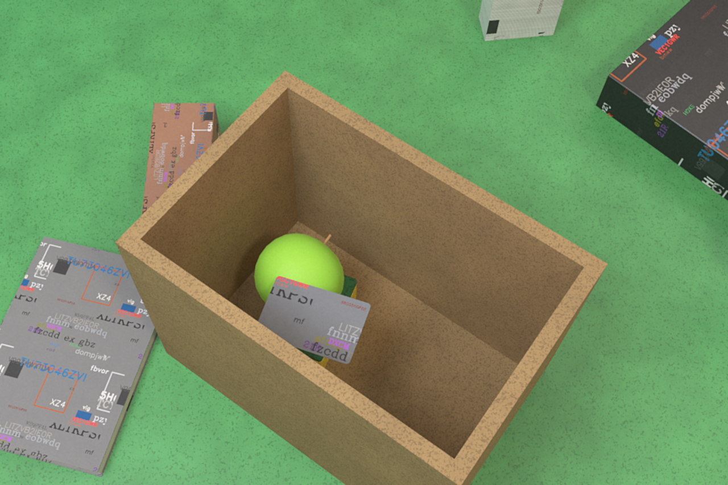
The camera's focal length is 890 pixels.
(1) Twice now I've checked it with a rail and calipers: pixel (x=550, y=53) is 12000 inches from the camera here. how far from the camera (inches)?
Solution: That 12000 inches doesn't fit this picture. I'd estimate 40 inches.
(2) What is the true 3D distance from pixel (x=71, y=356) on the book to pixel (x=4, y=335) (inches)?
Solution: around 3 inches
